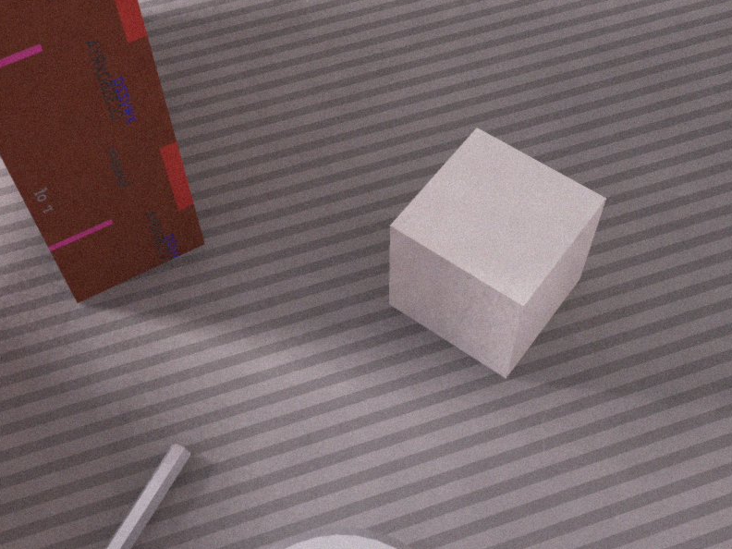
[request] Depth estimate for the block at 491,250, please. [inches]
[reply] 14.1in or so.
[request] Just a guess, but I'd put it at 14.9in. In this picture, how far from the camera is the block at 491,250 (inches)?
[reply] Maybe 14.1in.
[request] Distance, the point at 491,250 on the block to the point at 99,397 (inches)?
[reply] Around 6.5in, point to point.
